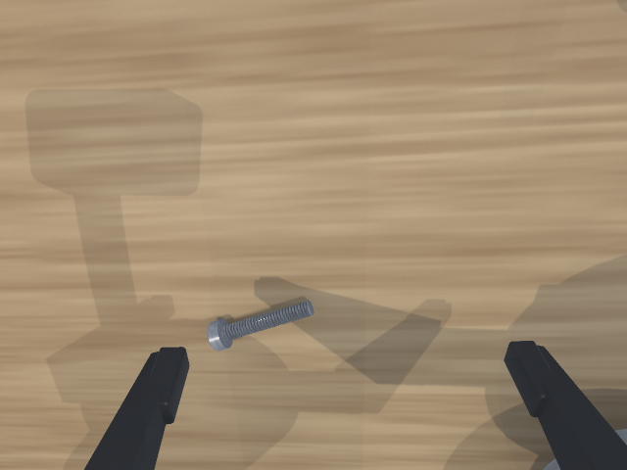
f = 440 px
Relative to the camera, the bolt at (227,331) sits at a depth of 16.4 centimeters.
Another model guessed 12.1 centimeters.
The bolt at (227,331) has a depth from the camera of 16.4 centimeters.
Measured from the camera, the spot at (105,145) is 14.8 centimeters away.
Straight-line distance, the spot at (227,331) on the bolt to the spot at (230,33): 10.2 centimeters.
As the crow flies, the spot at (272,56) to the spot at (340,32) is 2.1 centimeters.
